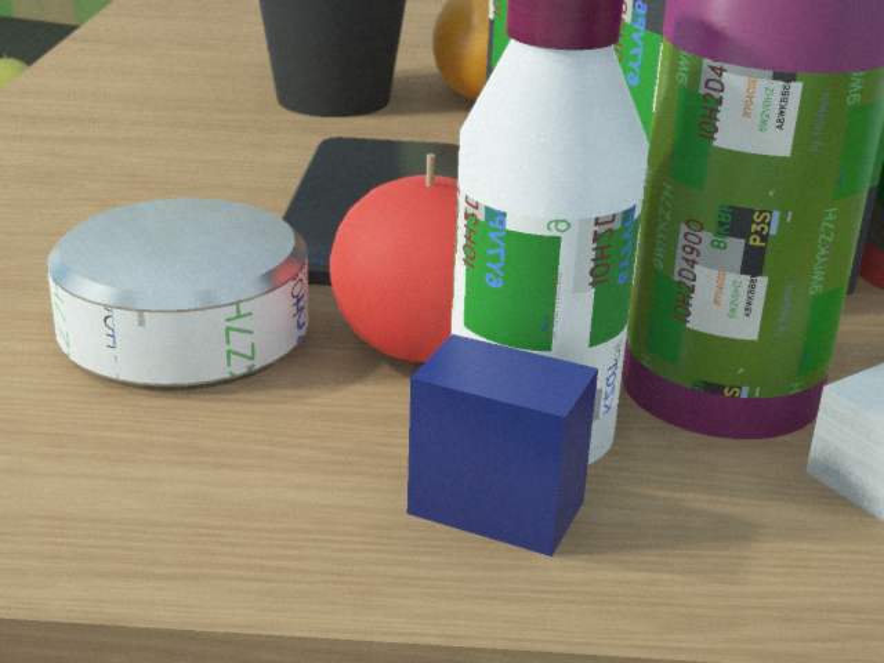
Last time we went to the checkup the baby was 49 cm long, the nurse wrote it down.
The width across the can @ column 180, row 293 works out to 8.1 cm.
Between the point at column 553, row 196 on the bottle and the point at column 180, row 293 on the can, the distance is 12.6 cm.
